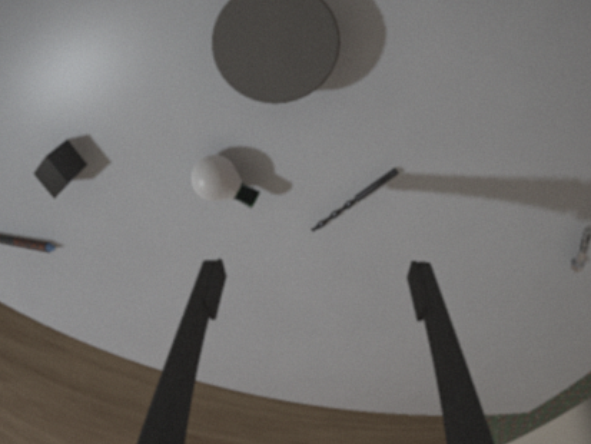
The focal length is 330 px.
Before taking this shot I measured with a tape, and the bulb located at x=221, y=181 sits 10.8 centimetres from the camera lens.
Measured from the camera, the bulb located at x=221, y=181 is 10.8 centimetres away.
